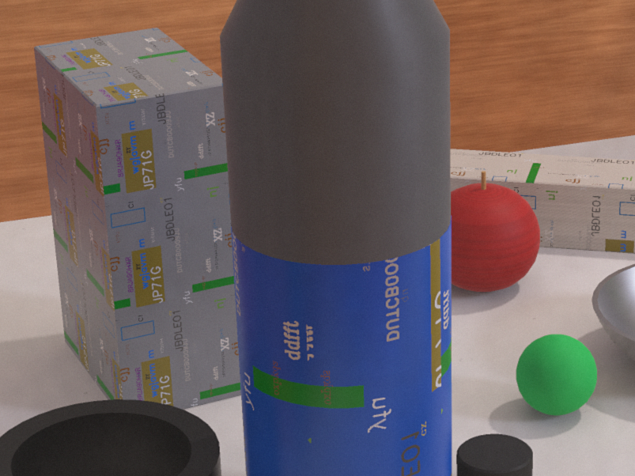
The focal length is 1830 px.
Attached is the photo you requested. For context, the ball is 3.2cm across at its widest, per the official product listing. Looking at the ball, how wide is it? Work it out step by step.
Physical span ≈ 3.2 cm, as given
No estimate is needed, so the answer is 3.2 cm.
